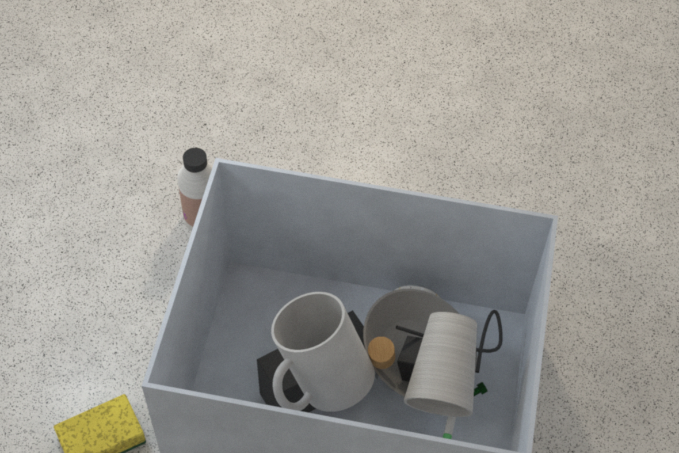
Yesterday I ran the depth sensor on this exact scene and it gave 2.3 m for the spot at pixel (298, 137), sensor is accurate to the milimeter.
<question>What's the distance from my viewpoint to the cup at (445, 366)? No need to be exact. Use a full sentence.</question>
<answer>The distance from the camera to the cup at (445, 366) is 1.7 m.</answer>
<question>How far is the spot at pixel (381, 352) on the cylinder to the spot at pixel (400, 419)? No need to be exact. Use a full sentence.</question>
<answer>The straight-line distance between the spot at pixel (381, 352) on the cylinder and the spot at pixel (400, 419) is 0.2 m.</answer>
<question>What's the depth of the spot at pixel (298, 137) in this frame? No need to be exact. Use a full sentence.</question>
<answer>Relative to the camera, the spot at pixel (298, 137) sits at a depth of 2.3 m.</answer>
